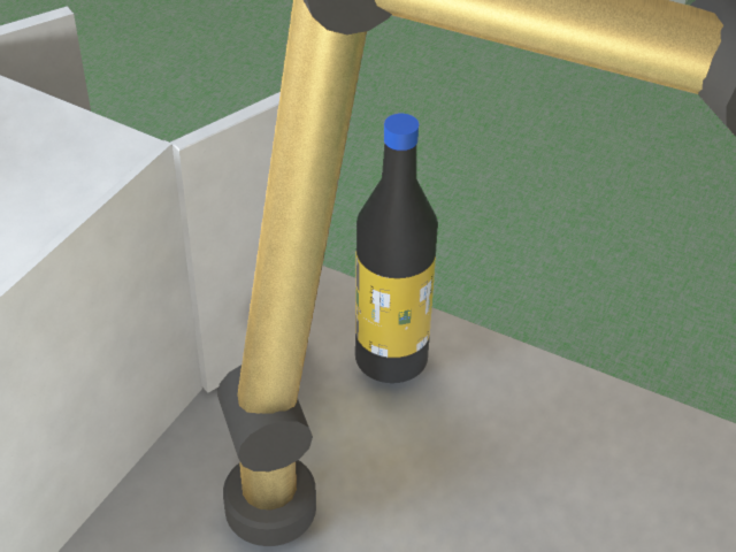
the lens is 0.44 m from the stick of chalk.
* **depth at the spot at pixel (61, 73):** 1.18 m.
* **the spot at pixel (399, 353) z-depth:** 1.21 m.
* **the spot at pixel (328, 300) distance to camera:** 1.33 m.
